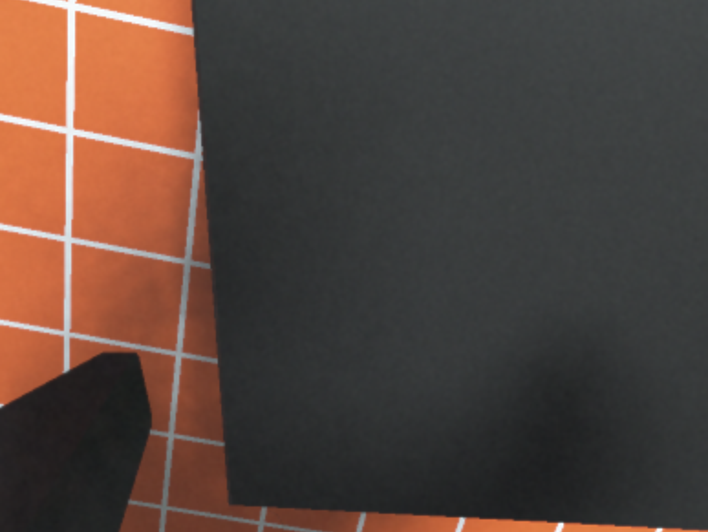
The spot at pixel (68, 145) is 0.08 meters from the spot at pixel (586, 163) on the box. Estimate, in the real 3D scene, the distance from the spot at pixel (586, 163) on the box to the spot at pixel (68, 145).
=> 0.08 meters
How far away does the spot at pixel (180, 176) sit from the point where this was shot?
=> about 0.144 meters
